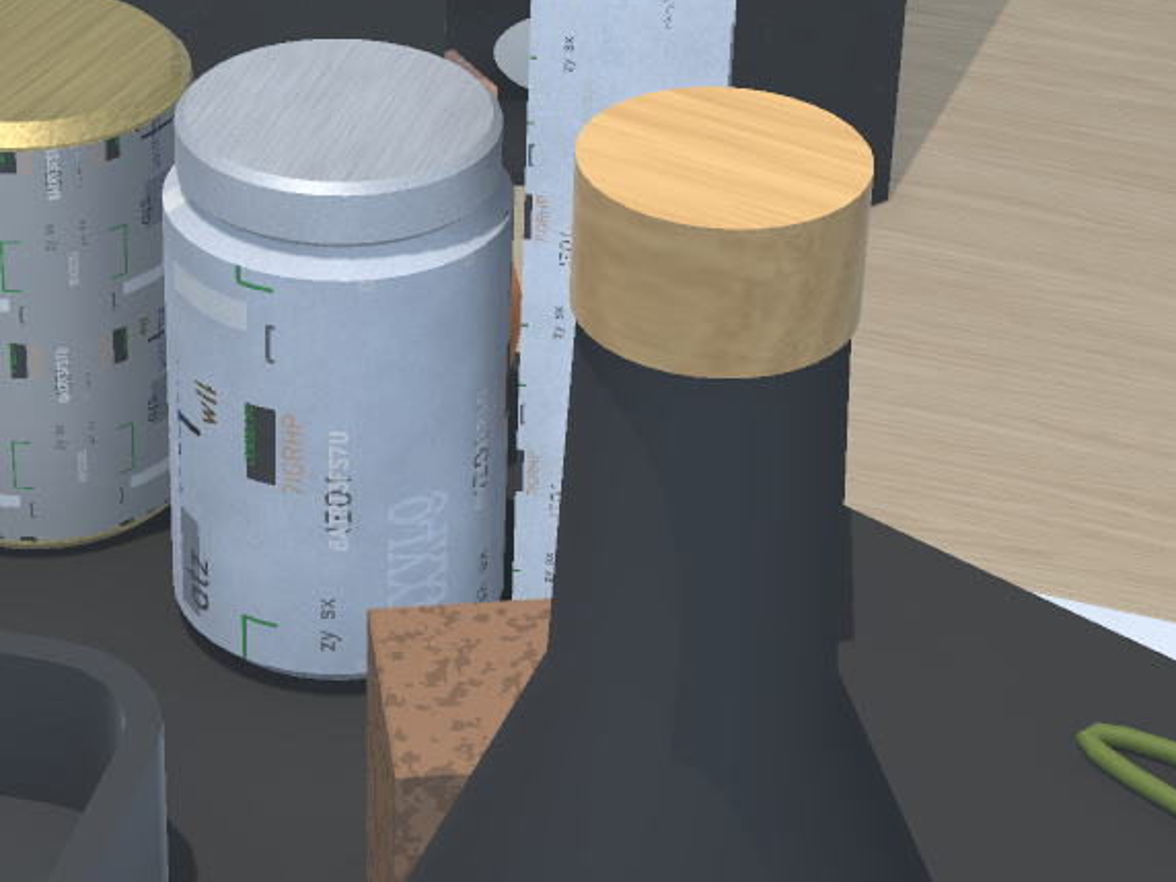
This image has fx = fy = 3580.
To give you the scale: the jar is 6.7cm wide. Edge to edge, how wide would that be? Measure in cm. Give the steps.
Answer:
Physical size ≈ 6.7 cm (your figure)
No estimate is needed, so the answer is 6.7 cm.
